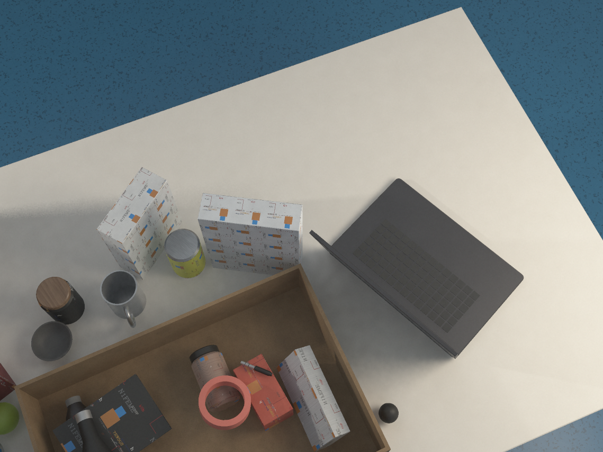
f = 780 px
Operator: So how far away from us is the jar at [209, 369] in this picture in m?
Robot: ~1.55 m
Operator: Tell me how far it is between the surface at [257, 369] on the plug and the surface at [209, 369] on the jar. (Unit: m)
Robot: ~0.1 m
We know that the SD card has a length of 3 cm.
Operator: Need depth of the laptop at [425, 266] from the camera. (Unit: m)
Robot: ~1.69 m
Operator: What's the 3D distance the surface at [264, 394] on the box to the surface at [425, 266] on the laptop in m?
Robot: ~0.45 m
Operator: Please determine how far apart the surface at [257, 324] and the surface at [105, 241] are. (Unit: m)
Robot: ~0.36 m
